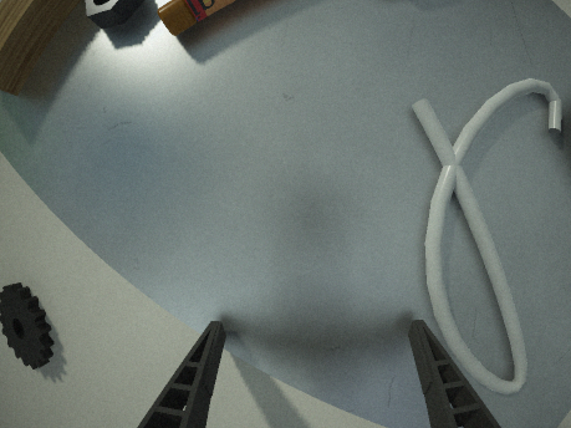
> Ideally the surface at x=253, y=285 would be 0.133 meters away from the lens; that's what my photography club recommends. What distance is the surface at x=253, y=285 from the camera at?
0.103 meters
